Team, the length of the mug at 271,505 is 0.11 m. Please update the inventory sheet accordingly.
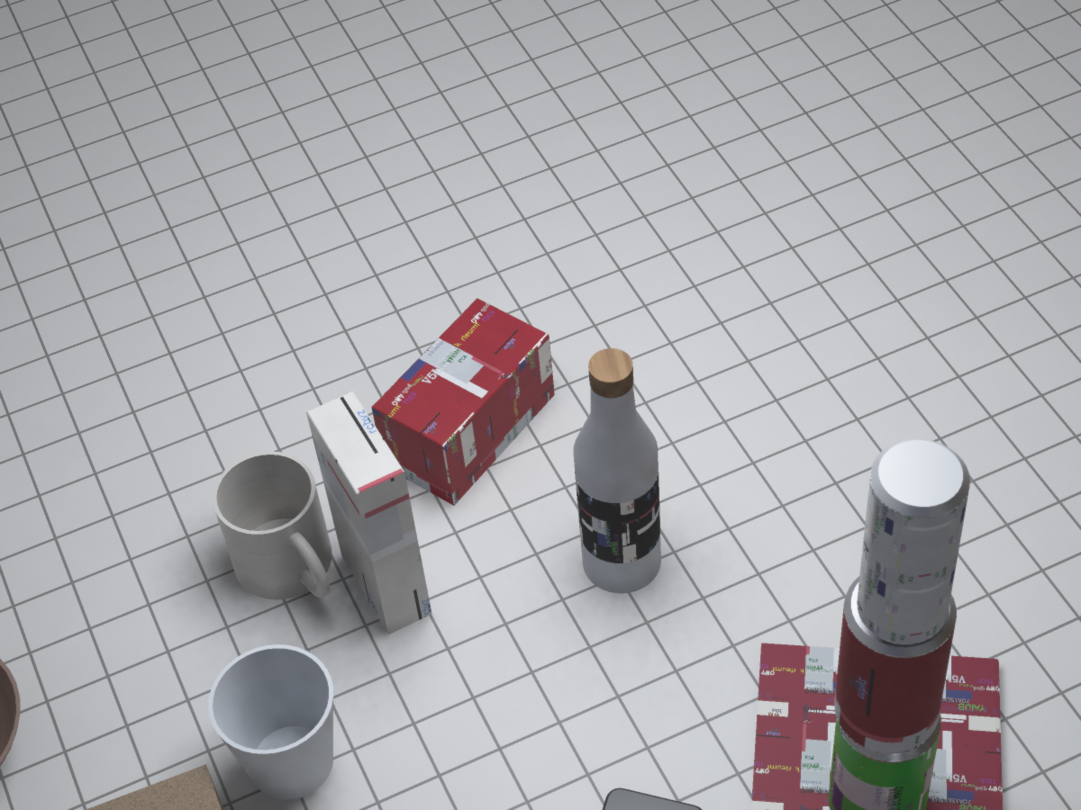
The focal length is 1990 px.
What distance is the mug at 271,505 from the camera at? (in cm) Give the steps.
True span = 11.0 cm (your figure)
Opposite edges: (254, 453), (290, 596)
Span in the image = √((290 - 254)² + (596 - 453)²) = 147 px
Depth = focal length × true span / span in the image = 1990 × 11.0 / 147 = 148.9 cm
